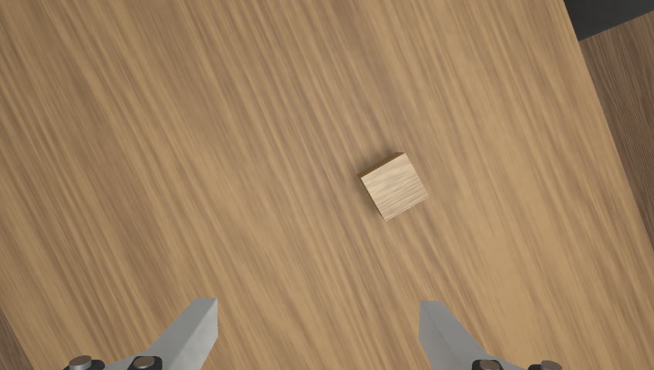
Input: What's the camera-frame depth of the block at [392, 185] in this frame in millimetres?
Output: 359
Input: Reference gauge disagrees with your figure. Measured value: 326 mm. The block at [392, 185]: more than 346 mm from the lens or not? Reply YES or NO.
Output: NO
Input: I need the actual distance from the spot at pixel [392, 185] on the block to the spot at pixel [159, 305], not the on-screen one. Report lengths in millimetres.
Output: 252
